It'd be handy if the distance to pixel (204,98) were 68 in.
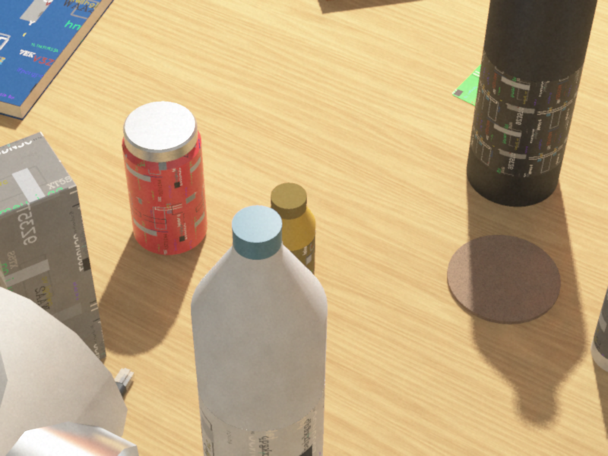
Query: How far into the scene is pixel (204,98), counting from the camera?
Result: Approximately 51.7 in.
